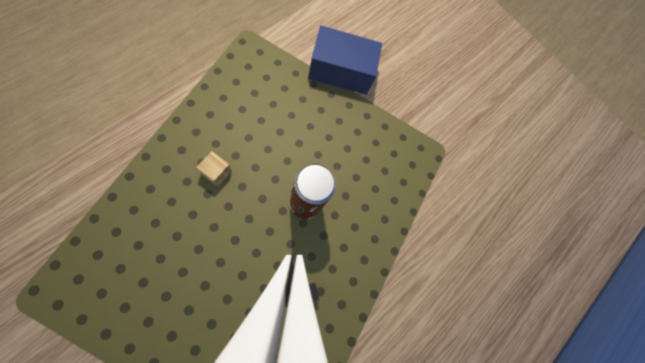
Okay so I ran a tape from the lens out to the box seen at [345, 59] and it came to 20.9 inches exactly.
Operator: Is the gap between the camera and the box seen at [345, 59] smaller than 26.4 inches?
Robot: Yes
